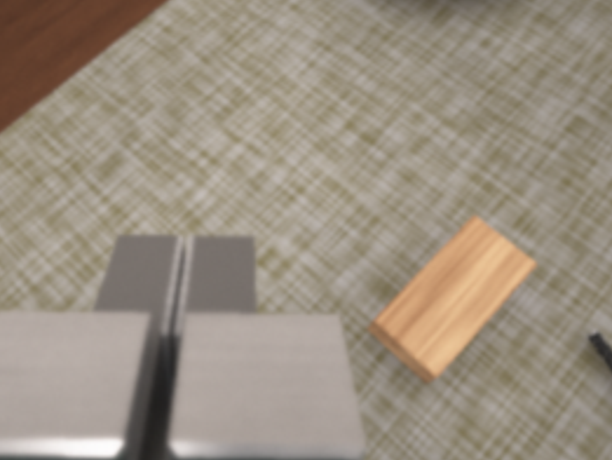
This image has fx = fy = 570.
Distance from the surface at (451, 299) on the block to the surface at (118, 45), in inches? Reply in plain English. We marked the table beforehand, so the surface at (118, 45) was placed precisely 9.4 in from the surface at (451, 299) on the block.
I'll go with the given 9.4 in.

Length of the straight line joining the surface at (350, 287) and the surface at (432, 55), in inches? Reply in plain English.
I get 6 in.

